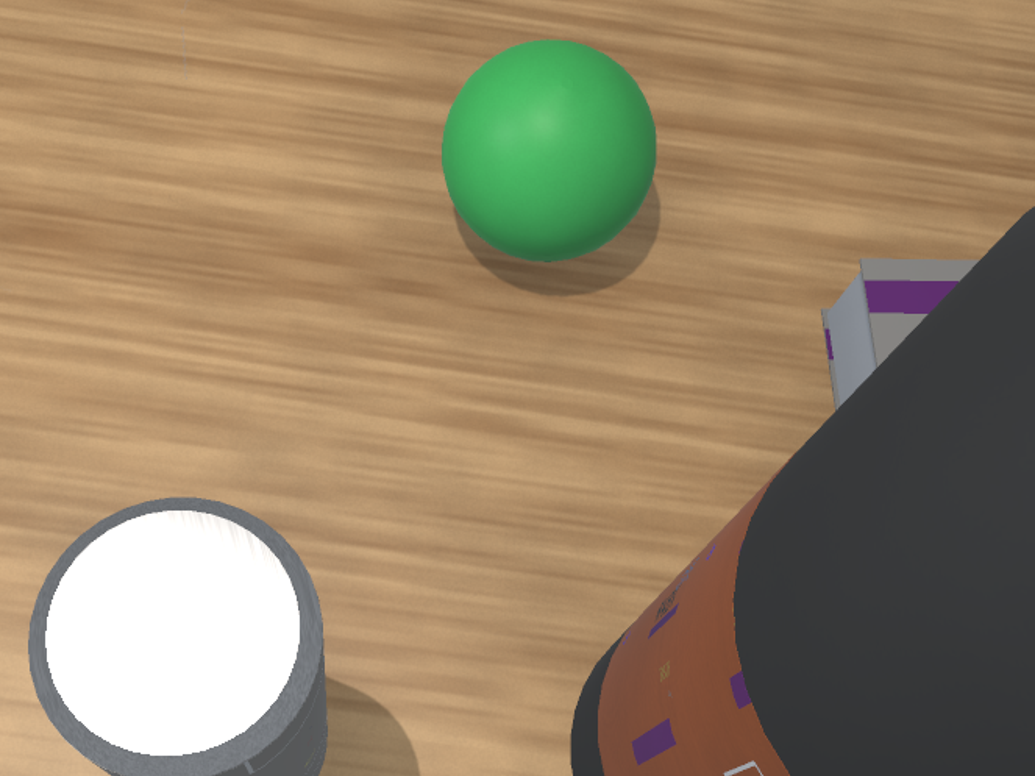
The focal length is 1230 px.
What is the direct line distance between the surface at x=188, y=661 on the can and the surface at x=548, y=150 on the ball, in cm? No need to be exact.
20 cm
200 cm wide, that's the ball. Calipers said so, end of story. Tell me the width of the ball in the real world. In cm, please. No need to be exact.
That 200 cm doesn't fit this picture. I'd estimate 6 cm.
